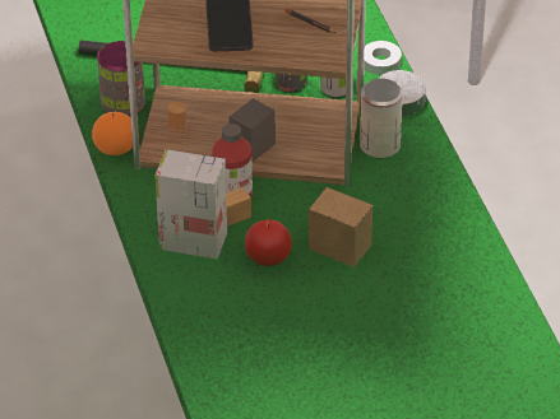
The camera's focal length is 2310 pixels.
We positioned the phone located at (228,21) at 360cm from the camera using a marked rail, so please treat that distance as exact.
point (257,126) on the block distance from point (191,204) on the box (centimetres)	23
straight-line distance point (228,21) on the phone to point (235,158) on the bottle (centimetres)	22
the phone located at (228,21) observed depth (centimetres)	360
